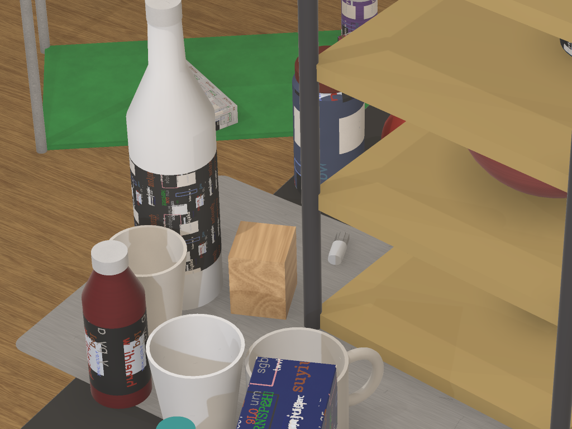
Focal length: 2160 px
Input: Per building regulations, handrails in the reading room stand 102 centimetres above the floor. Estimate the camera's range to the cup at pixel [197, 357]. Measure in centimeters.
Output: 180
